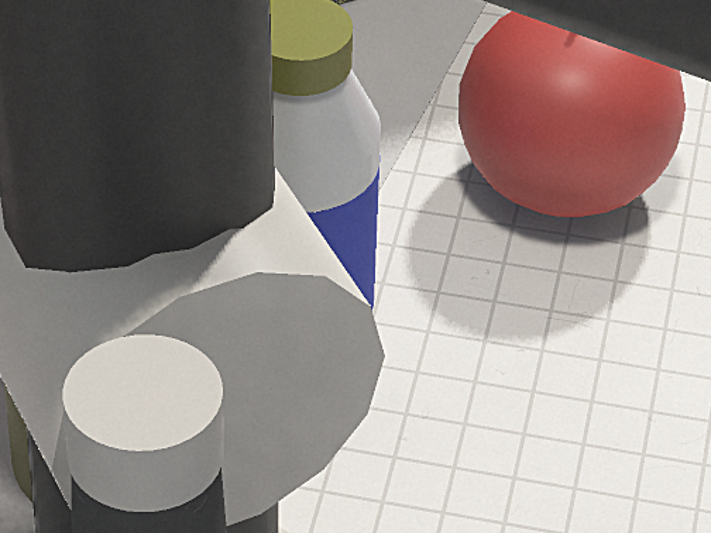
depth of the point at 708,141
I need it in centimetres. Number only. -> 90.1
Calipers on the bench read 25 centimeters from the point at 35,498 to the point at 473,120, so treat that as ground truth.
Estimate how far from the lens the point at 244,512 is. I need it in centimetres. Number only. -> 60.1
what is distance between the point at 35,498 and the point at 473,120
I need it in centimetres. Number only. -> 25
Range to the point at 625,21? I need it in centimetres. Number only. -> 47.9
